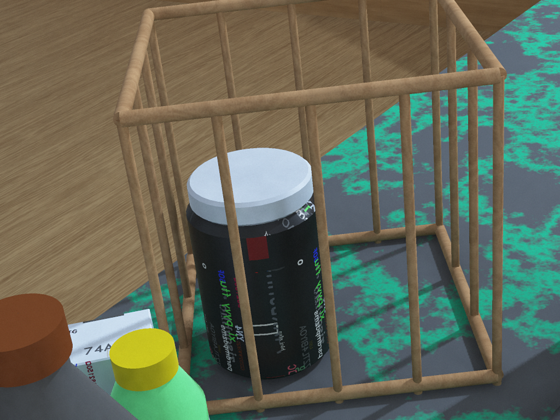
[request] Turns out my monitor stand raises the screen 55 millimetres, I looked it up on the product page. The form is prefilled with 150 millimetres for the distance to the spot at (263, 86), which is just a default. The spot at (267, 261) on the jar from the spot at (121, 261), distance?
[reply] 2015 millimetres
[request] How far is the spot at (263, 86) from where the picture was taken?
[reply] 3506 millimetres
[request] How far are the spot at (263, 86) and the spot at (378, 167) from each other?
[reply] 2723 millimetres
